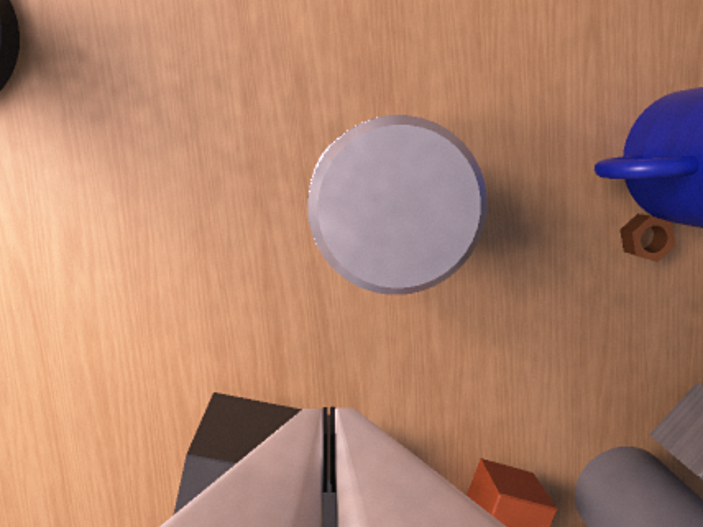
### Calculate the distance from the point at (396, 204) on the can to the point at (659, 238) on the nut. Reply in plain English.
I get 21.2 cm.

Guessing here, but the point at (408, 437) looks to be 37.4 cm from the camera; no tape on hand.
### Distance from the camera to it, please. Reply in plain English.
I'd say 35.2 cm.

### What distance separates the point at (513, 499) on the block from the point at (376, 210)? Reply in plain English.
Just about 21.6 cm.

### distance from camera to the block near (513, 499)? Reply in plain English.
Approximately 32.2 cm.

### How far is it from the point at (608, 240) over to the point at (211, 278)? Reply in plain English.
Looks like 25.1 cm.

